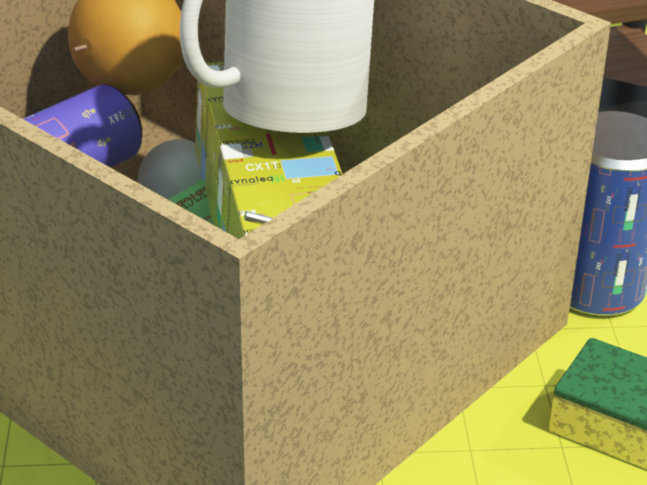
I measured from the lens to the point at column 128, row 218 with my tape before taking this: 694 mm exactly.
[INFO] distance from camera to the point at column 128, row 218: 694 mm
